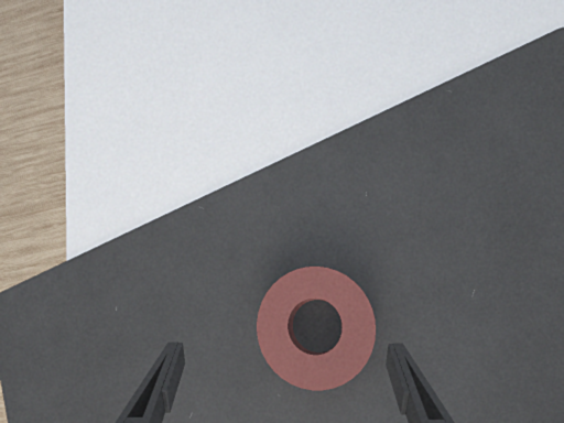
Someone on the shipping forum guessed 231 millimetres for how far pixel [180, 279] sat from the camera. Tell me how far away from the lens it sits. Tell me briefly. 281 millimetres.
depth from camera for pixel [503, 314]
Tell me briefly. Estimated at 238 millimetres.
